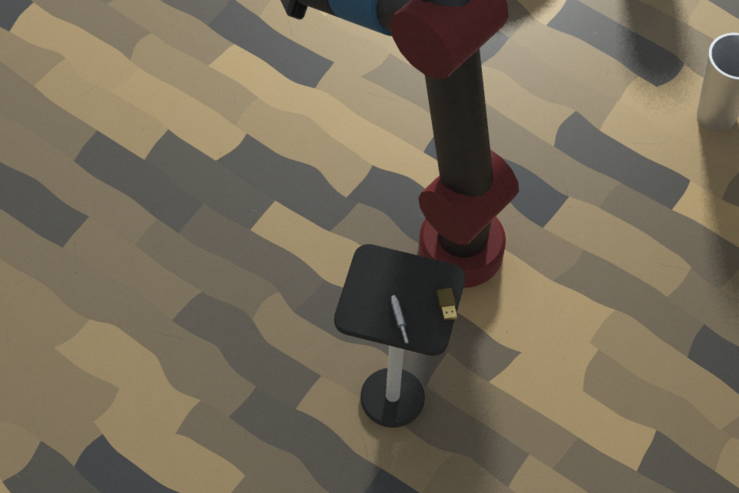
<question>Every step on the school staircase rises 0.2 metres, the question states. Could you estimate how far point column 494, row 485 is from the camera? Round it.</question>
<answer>1.5 metres</answer>
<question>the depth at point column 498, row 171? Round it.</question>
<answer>1.6 metres</answer>
